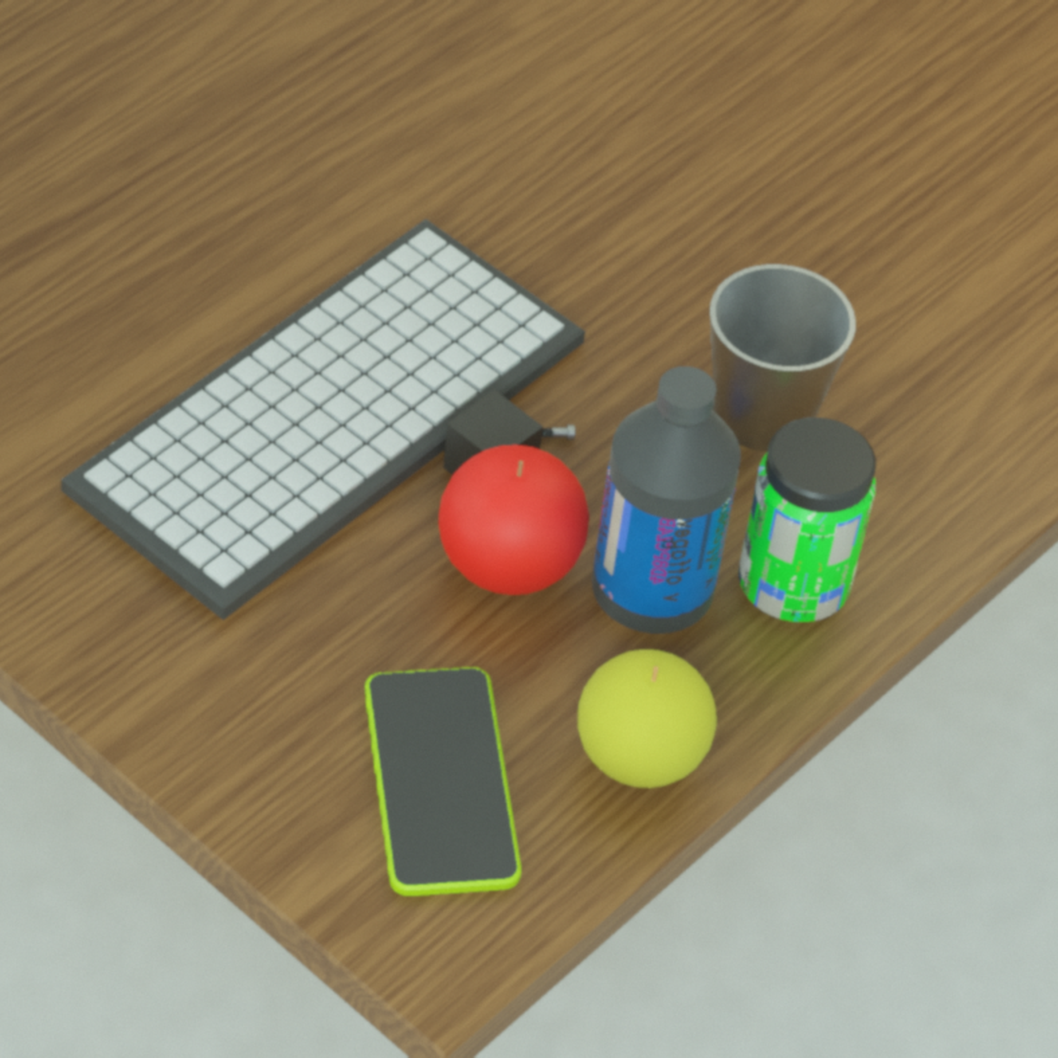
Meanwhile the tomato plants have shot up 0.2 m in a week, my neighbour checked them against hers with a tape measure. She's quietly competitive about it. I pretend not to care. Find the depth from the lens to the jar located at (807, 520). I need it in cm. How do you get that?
Real size ≈ 6.1 cm
Edges: (752, 505), (863, 533)
Size in pixels = √((863 - 752)² + (533 - 505)²) = 114 px
Focal length ≈ 3310 px
Depth = focal length × real size / size in pixels = 3310 × 6.1 / 114 = 177.1 cm
